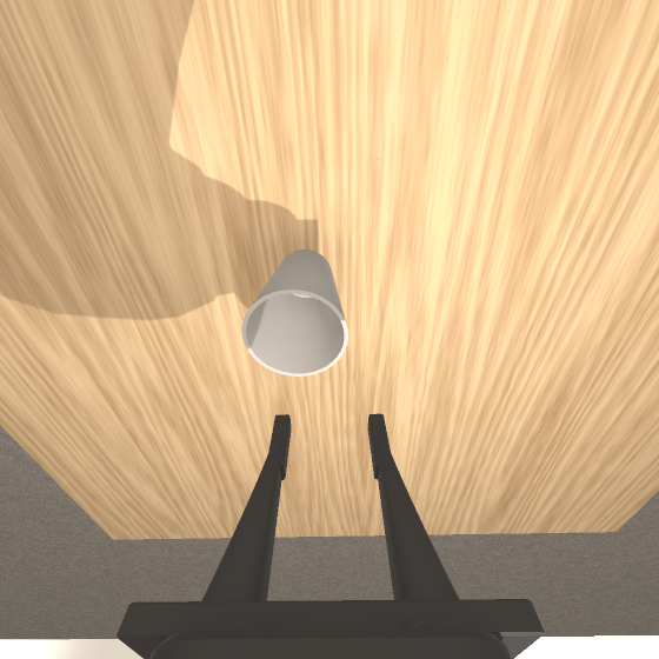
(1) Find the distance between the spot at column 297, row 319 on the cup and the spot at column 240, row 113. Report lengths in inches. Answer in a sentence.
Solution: A straight line from the spot at column 297, row 319 on the cup to the spot at column 240, row 113 would be 6.8 inches long.
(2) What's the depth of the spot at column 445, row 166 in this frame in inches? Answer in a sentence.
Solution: Measured from the camera, the spot at column 445, row 166 is 10.3 inches away.
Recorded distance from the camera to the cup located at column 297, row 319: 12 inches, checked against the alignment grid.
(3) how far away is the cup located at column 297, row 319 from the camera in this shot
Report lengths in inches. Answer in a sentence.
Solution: The cup located at column 297, row 319 is at a depth of 12 inches.
